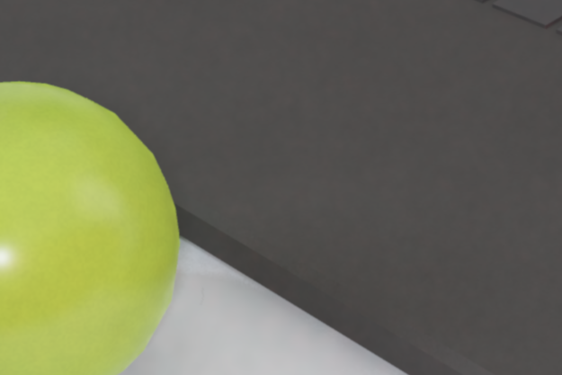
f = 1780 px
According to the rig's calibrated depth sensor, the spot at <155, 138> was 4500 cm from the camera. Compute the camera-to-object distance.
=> Roughly 38 cm. The 4500 cm figure must have the wrong number or unit.
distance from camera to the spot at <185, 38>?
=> 42 cm
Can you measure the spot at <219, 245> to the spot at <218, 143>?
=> 3 cm
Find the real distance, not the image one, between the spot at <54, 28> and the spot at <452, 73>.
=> 10 cm
